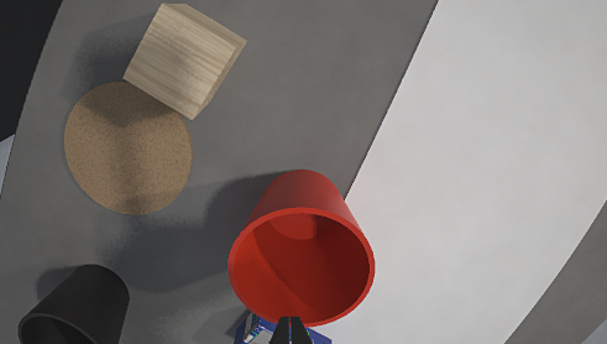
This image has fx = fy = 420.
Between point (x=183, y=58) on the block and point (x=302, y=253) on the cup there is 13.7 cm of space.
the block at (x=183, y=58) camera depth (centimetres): 18.8
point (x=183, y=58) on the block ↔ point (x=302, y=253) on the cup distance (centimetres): 13.7
